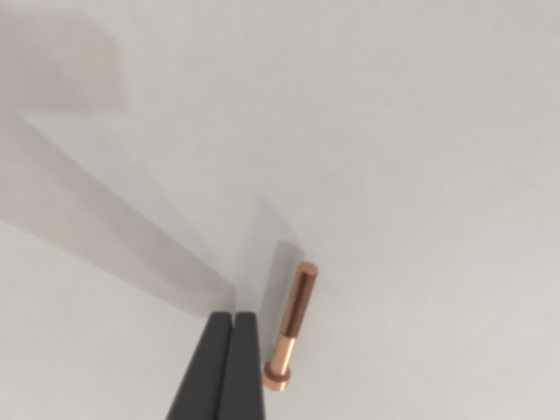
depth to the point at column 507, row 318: 4.1 inches.
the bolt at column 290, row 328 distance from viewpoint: 3.8 inches.
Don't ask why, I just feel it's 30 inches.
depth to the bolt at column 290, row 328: 3.8 inches.
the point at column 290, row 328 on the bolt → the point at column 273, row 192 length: 1.4 inches.
